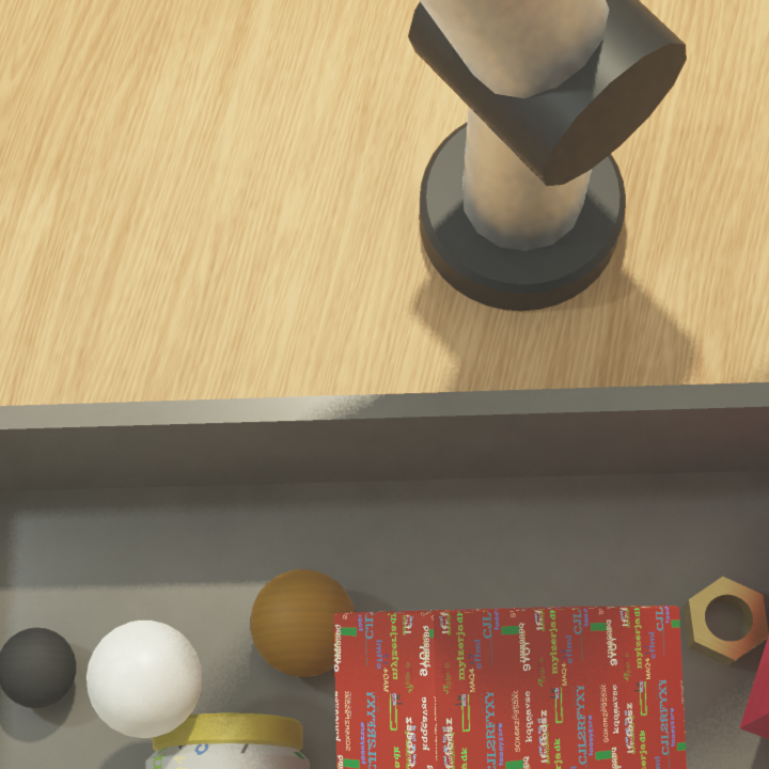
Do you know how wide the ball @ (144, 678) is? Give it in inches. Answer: 2.2 inches.
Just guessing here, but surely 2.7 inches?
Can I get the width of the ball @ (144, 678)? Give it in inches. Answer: 2.2 inches.
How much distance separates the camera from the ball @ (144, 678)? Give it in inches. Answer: 30.4 inches.
